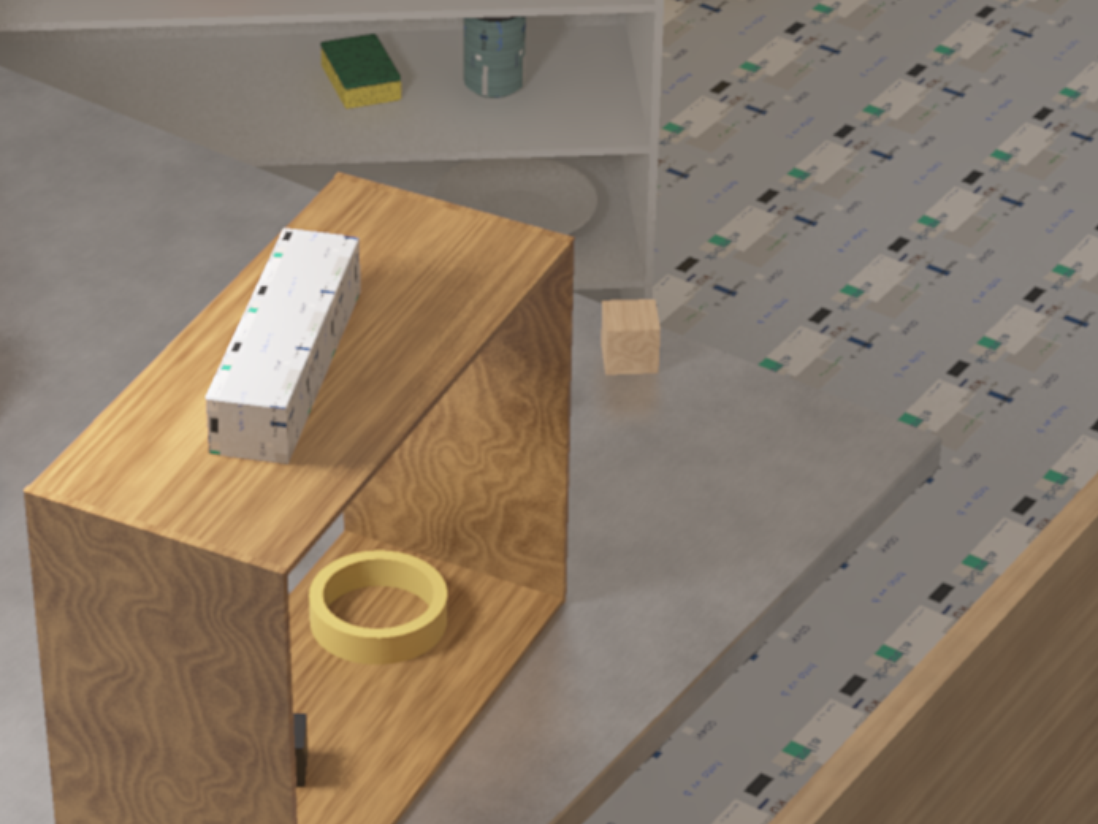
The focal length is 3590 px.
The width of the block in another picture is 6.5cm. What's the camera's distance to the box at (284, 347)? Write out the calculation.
True size ≈ 5.8 cm
Edges: (239, 327), (328, 364)
Size in the image = √((328 - 239)² + (364 - 327)²) = 96 px
Distance = focal length · true size / size in the image = 3590 · 5.8 / 96 = 216.9 cm
